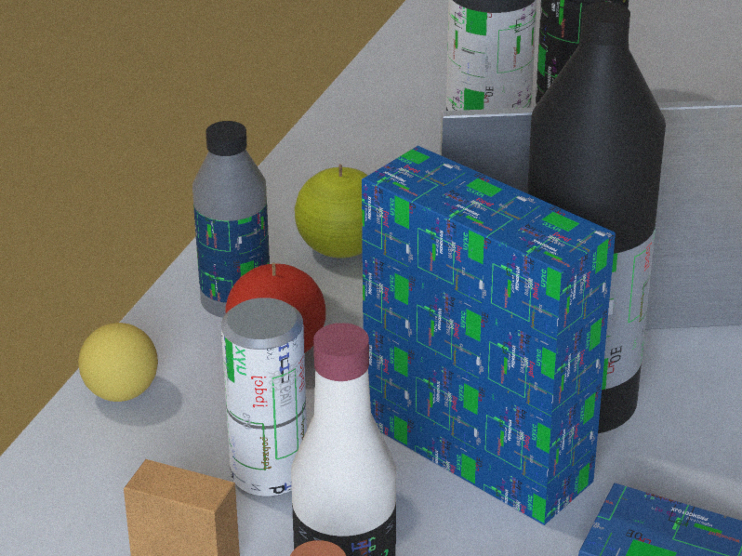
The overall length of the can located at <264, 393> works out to 5 inches.
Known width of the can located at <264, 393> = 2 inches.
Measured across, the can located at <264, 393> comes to 2 inches.
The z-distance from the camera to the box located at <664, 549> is 42 inches.
